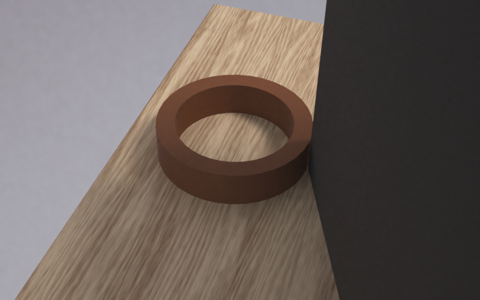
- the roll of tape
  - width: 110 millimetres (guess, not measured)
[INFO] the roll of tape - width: 95 millimetres.
